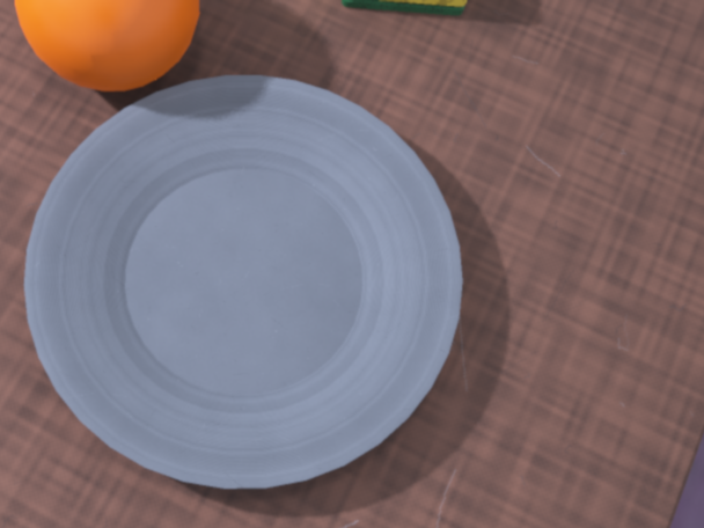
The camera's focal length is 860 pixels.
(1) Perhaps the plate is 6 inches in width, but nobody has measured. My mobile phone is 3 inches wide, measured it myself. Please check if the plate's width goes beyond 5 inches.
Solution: yes
